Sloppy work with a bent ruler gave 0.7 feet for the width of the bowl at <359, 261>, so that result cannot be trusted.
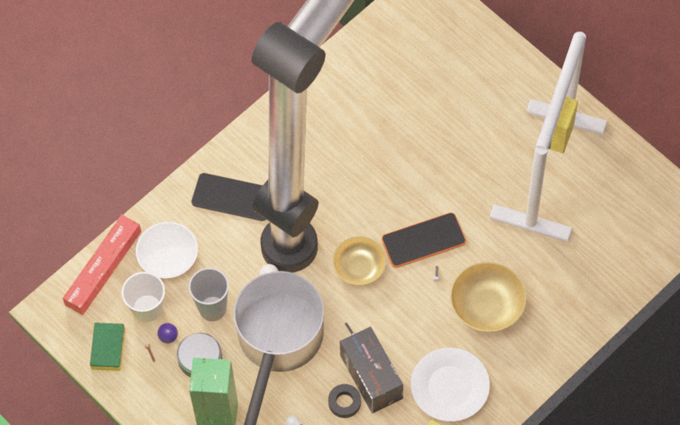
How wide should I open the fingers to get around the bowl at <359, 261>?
Probably around 0.3 feet.
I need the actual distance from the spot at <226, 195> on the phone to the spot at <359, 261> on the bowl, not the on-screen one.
Approximately 1 foot.
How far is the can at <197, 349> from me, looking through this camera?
13.4 feet.
